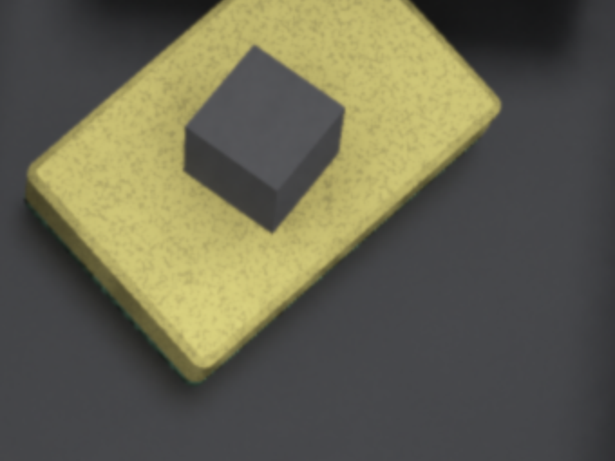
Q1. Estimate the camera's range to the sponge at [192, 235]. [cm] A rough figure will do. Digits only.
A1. 78

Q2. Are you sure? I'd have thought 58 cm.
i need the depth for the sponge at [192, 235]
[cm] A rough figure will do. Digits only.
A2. 78

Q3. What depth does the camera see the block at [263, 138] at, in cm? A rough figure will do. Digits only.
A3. 75

